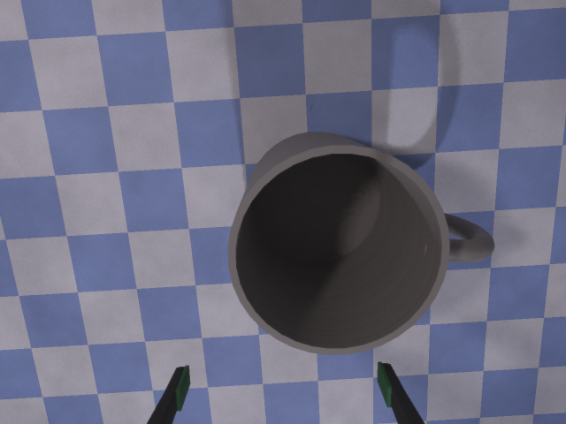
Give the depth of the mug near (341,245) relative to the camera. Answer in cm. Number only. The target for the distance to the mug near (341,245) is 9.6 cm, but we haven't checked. 25.6
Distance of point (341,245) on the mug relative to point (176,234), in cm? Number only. 10.5
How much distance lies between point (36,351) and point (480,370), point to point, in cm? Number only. 30.6
